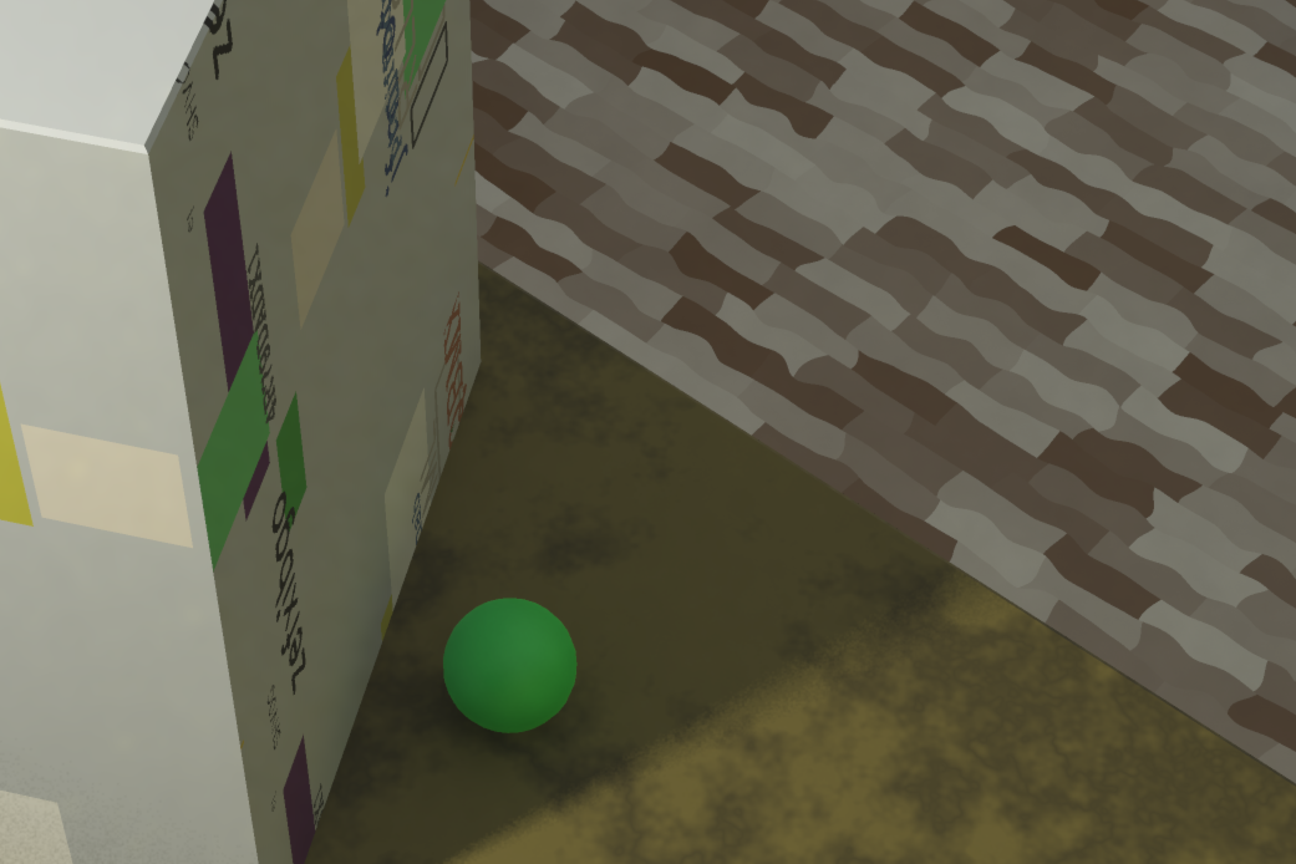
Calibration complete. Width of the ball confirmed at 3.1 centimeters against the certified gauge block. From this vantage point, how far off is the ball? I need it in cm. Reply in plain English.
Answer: 66.1 centimetres from the camera.
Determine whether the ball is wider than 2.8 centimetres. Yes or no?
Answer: yes
